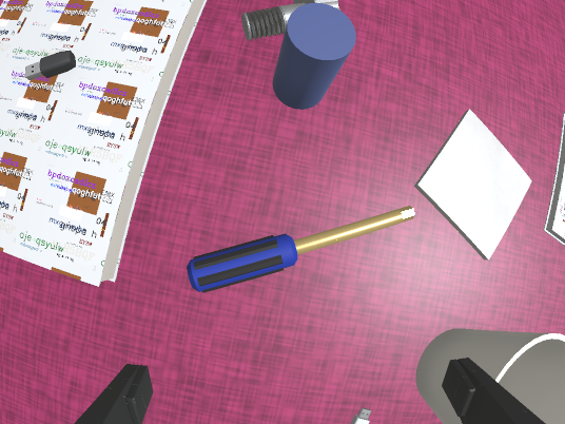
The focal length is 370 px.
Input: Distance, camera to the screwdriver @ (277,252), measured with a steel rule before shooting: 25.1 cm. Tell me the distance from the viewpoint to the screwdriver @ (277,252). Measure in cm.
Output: 25.1 cm.
